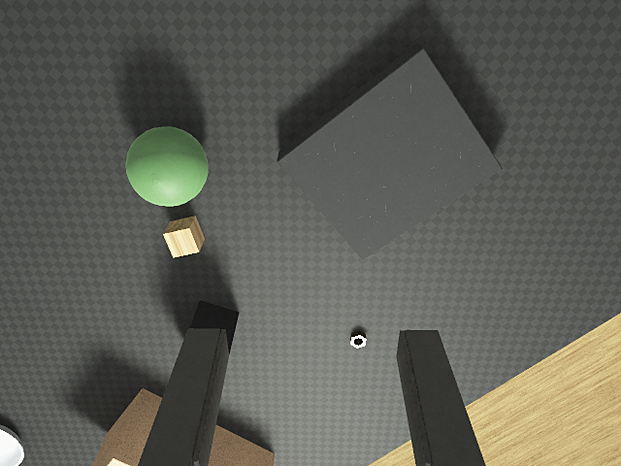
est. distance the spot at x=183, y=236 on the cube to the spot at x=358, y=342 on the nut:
0.22m
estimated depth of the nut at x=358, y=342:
0.54m
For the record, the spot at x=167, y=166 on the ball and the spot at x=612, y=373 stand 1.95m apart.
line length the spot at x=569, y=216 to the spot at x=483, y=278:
0.11m
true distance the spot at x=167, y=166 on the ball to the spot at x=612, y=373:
1.95m
